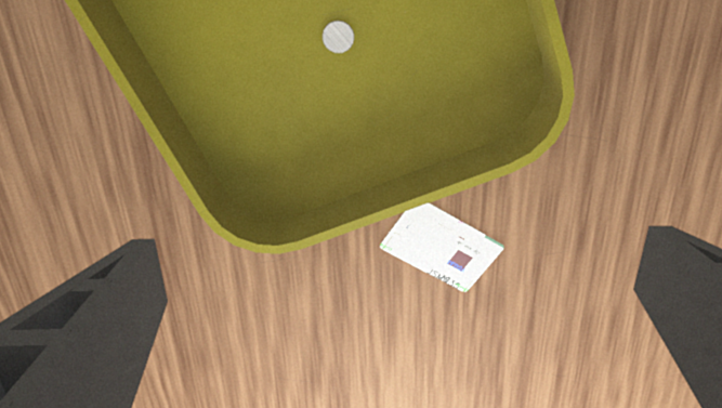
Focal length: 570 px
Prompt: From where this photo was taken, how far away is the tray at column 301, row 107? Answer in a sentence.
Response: I'd say 40.2 cm.

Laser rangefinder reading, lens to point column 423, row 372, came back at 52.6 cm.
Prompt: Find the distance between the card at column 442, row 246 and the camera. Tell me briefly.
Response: Depth: 46 cm.

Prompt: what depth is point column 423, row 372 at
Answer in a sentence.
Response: It's 52.6 cm away.

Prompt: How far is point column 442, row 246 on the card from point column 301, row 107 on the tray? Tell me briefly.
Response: 15.9 cm

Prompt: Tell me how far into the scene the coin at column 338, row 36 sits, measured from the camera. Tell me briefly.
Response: Depth: 37.7 cm.

